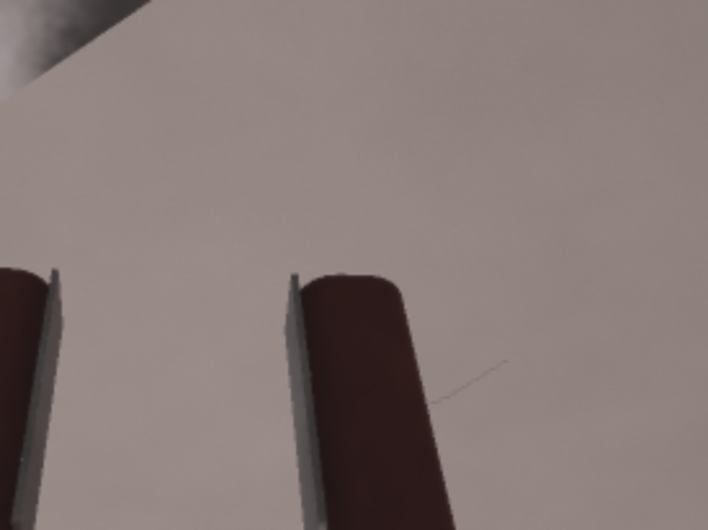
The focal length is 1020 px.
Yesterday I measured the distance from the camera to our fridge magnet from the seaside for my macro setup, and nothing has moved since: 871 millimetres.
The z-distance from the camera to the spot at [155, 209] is 185 millimetres.
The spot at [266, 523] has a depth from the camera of 249 millimetres.
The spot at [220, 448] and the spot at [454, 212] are 79 millimetres apart.
